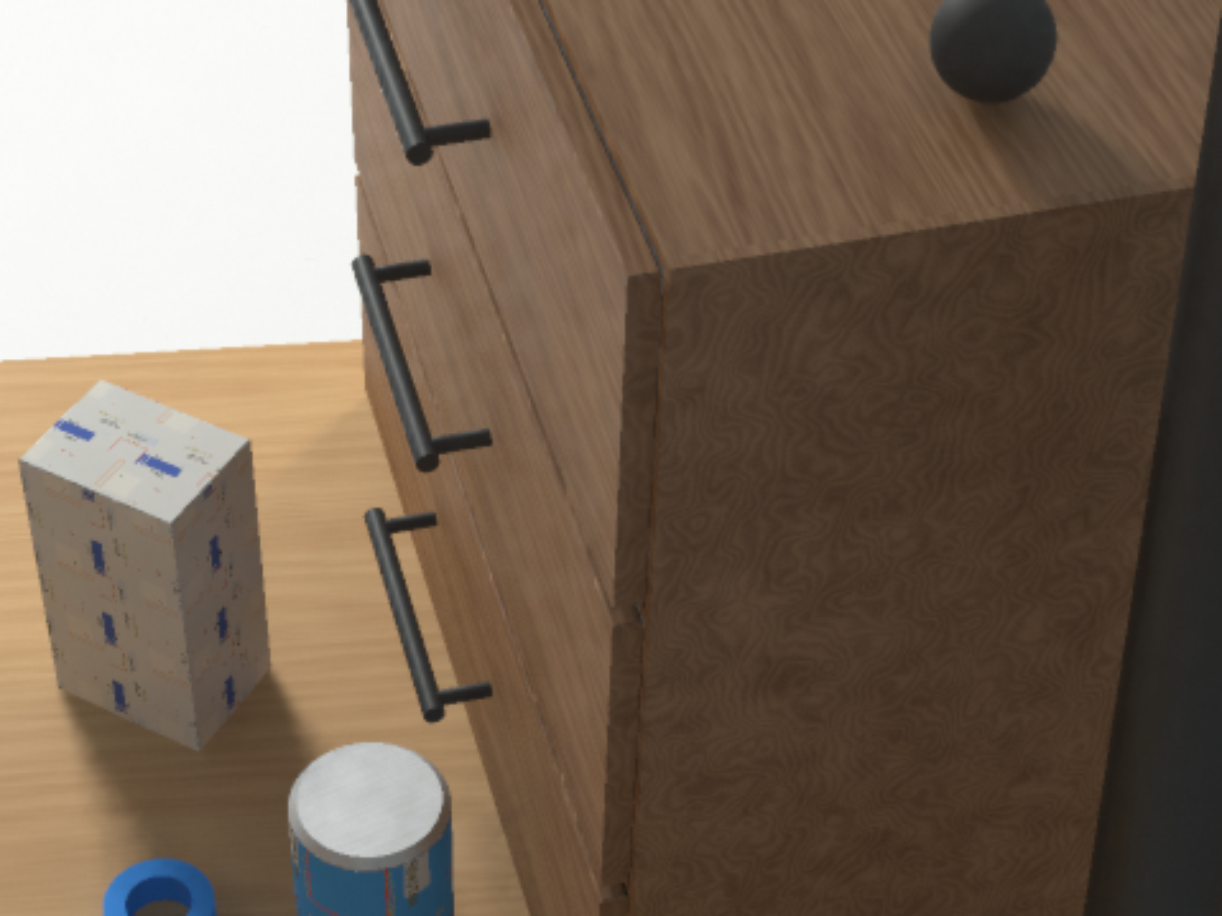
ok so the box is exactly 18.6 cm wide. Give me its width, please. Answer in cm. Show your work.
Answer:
True size = 18.6 cm (given)
There's nothing to calculate: the width is 18.6 cm.
